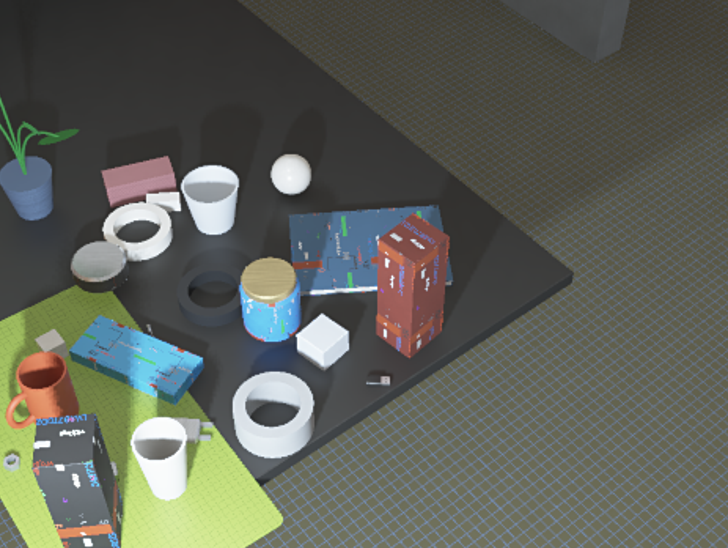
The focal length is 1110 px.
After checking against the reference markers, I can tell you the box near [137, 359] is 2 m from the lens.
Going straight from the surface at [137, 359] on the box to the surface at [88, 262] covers 0.26 m.
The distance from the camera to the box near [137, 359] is 2 m.
